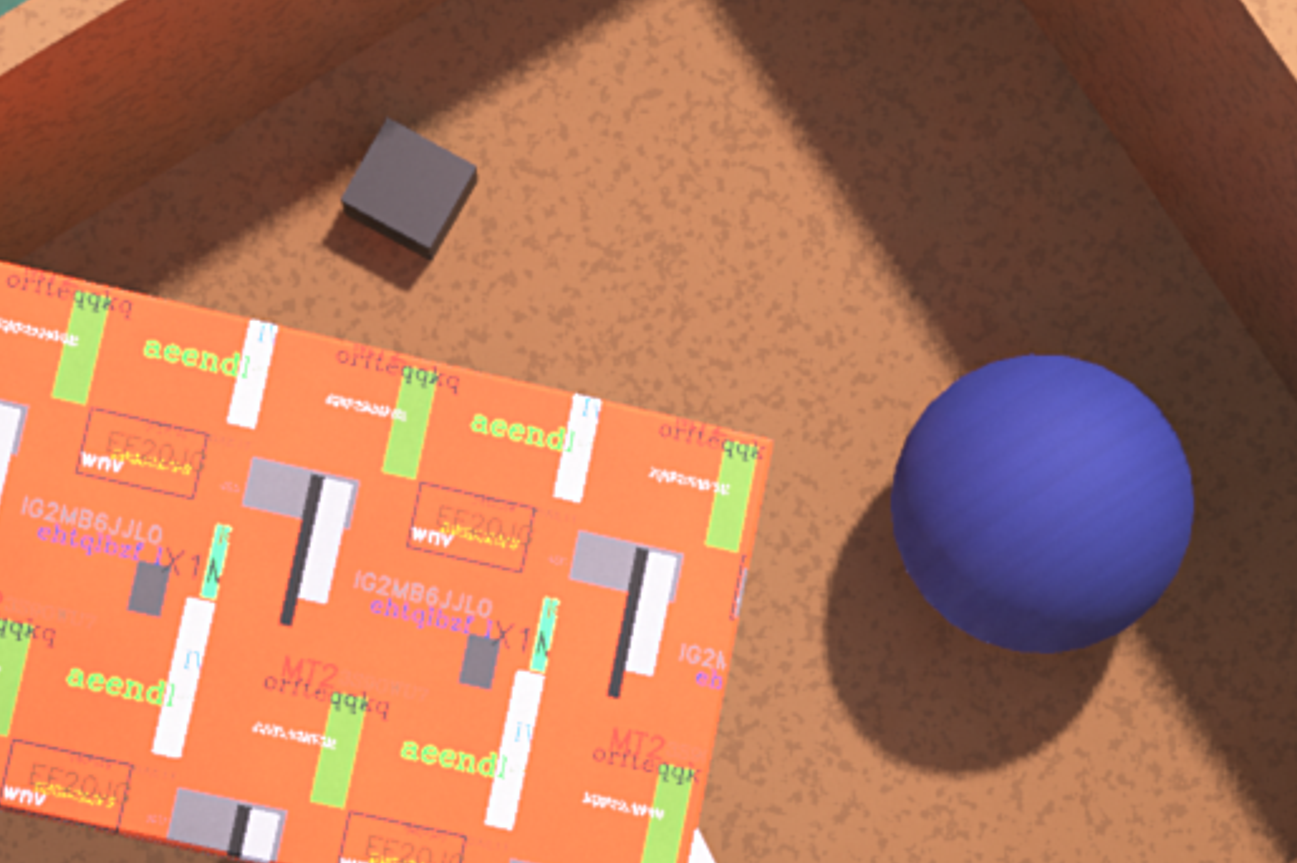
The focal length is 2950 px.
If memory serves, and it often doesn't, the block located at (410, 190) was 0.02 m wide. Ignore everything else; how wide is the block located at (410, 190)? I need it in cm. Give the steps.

Distance ≈ 69.3 cm
Edges: (363, 164), (458, 216)
Apparent size = √((458 − 363)² + (216 − 164)²) = 108 px
Actual size = distance × apparent size / focal length = 69.3 × 108 / 2950 = 2.5 cm
